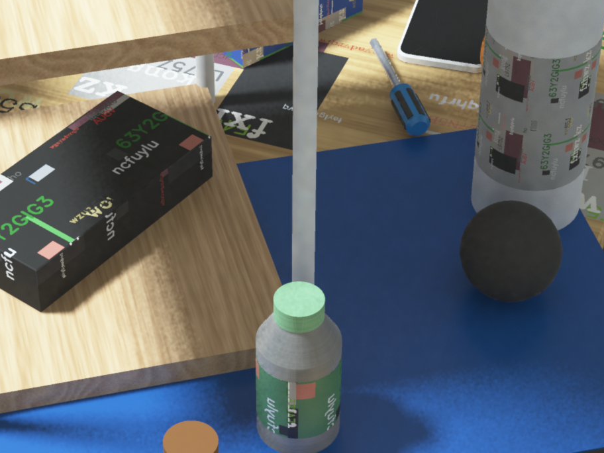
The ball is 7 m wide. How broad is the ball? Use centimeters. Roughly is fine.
It looks closer to 7 cm, so I'd double-check that 7 m.
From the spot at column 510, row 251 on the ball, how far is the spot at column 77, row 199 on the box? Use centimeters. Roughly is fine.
29 cm.
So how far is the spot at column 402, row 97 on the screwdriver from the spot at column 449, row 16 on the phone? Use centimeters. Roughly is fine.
13 cm.
